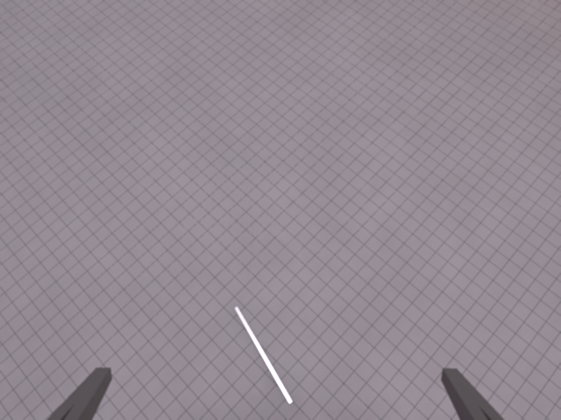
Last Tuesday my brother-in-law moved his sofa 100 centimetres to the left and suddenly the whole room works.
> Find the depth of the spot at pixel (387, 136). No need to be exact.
roughly 41 centimetres
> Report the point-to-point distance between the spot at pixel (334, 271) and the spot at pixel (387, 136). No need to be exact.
roughly 14 centimetres
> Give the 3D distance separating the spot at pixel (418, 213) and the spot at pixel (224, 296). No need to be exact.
roughly 18 centimetres
